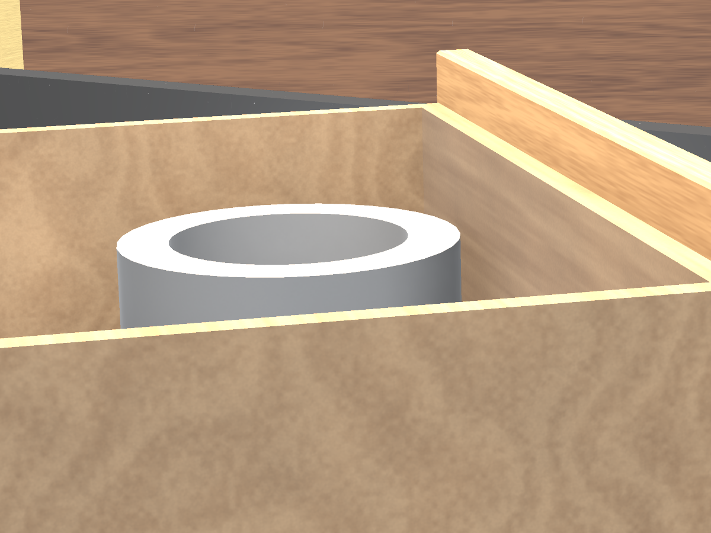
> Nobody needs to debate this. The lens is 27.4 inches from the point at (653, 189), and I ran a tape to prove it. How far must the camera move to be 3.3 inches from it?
24.1 inches
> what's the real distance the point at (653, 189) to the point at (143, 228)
around 10.4 inches
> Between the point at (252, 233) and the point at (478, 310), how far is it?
around 12.5 inches
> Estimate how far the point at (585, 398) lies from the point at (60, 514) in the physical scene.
around 5.7 inches
